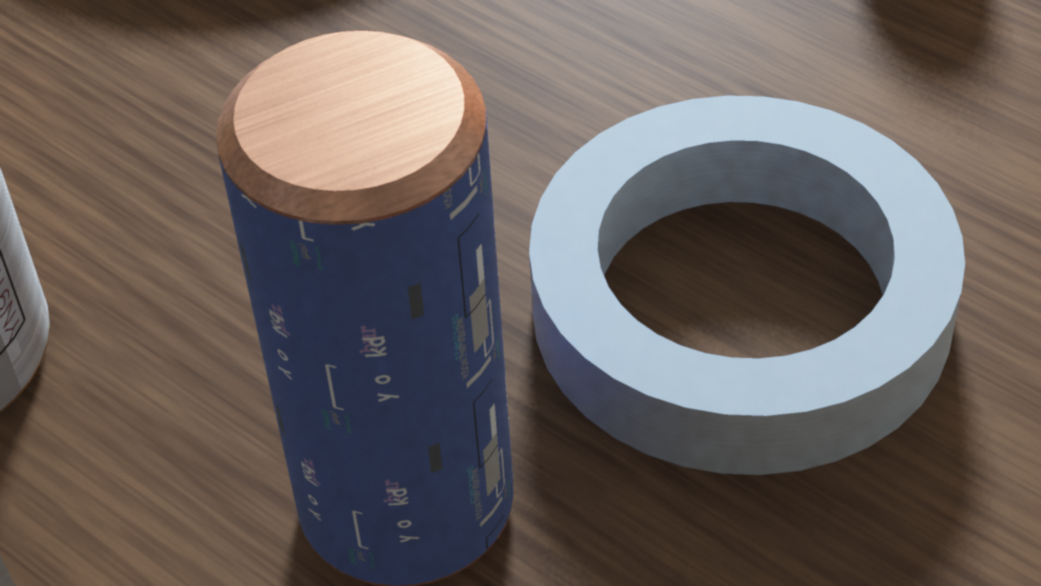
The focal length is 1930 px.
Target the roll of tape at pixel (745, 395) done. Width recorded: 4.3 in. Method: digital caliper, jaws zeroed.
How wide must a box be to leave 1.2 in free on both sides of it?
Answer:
6.7 in
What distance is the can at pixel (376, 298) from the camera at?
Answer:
15 in
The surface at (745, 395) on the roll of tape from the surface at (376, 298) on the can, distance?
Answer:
4.8 in
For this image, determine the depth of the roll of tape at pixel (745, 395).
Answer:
18.4 in
